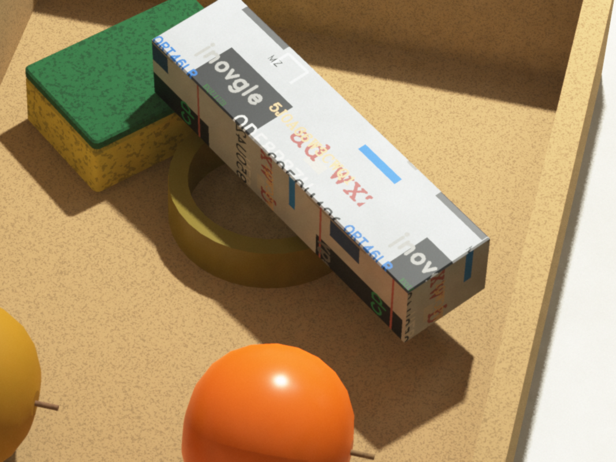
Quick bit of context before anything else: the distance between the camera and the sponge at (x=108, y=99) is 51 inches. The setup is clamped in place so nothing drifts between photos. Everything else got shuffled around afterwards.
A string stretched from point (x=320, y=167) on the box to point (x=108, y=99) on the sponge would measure 5 inches.
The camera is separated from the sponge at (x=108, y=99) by 51 inches.
